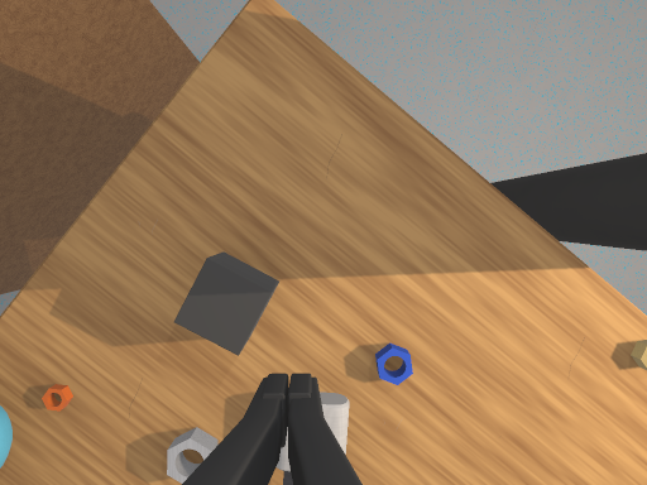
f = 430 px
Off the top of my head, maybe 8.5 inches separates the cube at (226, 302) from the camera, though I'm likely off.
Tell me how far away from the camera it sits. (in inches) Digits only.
8.6
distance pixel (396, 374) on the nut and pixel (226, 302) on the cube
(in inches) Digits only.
4.3
